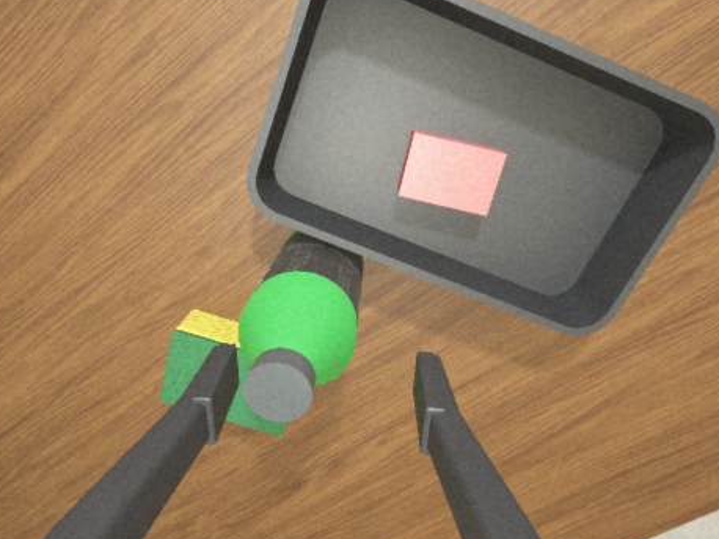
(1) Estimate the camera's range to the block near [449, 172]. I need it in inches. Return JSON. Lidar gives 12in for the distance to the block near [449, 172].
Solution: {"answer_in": 12}
